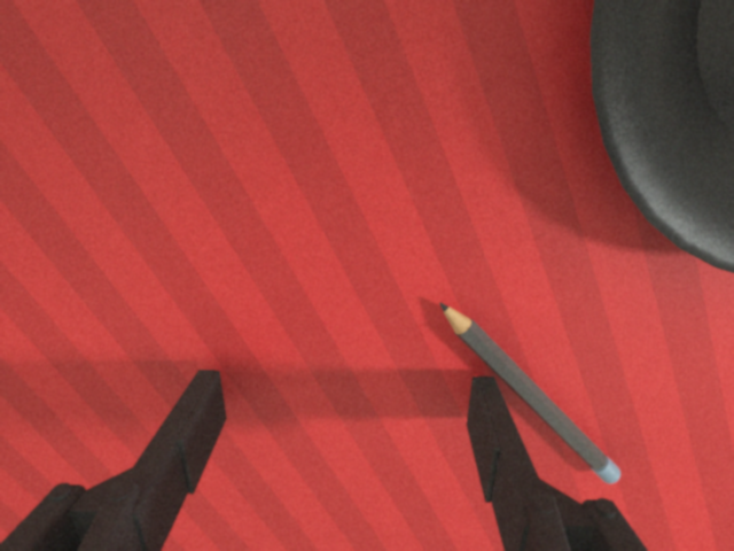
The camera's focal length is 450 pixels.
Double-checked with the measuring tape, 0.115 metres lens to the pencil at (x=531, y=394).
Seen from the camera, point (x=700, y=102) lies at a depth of 0.086 metres.
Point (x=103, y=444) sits 0.137 metres from the camera.
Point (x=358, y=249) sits 0.106 metres from the camera.
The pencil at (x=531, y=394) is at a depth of 0.115 metres.
